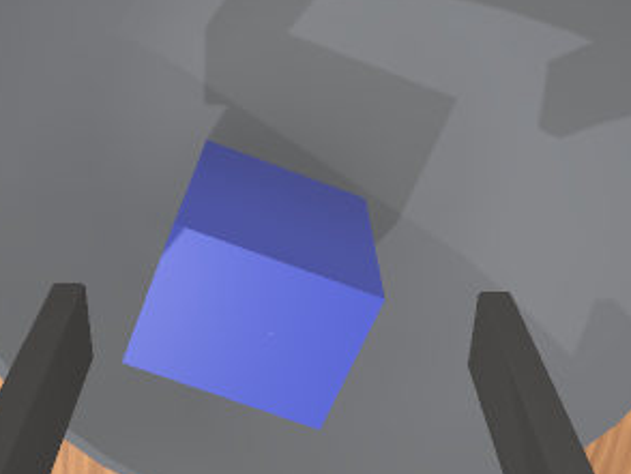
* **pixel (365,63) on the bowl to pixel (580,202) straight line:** 6 cm
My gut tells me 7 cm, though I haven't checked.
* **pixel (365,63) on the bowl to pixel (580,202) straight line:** 6 cm
